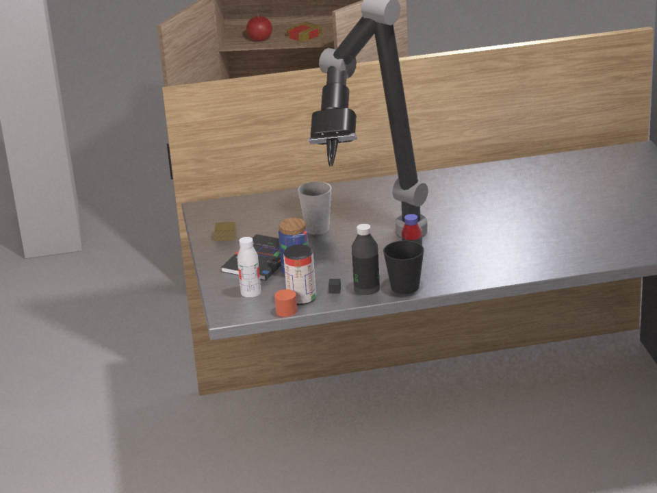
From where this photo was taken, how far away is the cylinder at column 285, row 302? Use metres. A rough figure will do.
3.3
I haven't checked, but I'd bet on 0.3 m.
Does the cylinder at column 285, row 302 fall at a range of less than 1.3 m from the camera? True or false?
false
